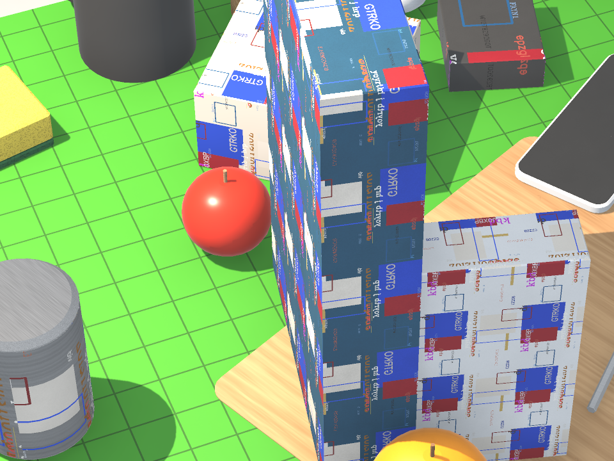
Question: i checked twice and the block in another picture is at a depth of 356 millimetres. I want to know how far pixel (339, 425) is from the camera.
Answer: ~1212 millimetres

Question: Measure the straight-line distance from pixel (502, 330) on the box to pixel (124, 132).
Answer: ~406 millimetres

